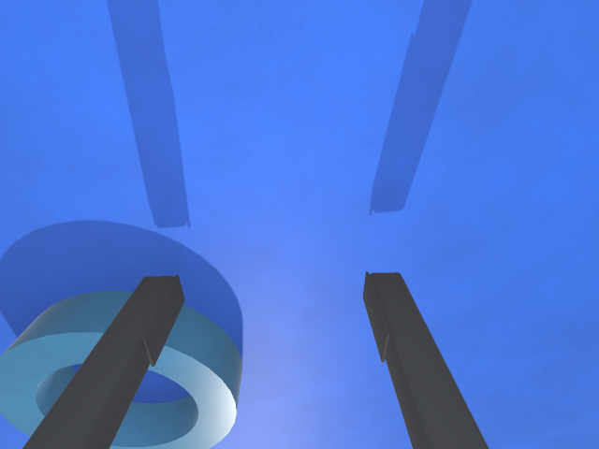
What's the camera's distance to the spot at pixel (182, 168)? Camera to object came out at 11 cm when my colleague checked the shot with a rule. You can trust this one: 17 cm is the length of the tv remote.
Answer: 11 cm
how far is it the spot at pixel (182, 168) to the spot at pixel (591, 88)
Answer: 15 cm
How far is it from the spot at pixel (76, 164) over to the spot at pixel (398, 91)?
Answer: 12 cm
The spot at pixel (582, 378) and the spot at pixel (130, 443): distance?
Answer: 28 cm
